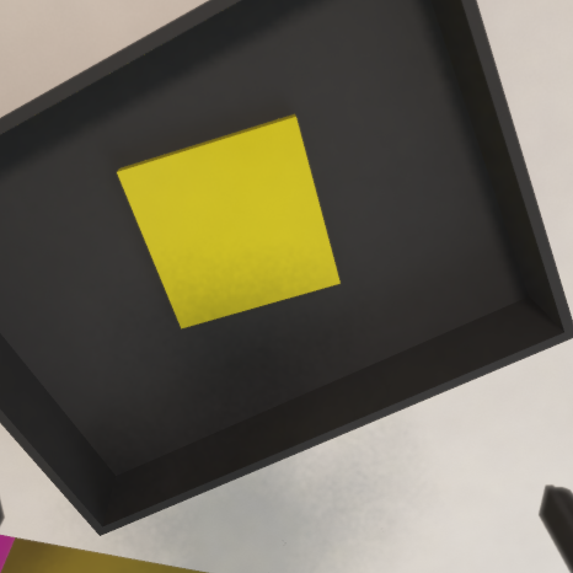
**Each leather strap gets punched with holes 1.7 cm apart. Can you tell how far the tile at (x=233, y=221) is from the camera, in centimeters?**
22.8 cm

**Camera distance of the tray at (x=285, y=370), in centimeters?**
26.3 cm

